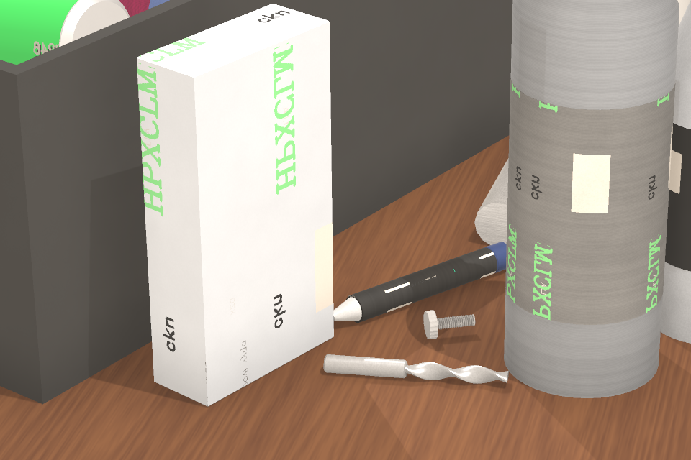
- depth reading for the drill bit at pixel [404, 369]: 109 centimetres
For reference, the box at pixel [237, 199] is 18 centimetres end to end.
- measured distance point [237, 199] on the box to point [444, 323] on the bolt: 15 centimetres
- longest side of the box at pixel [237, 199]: 18 centimetres
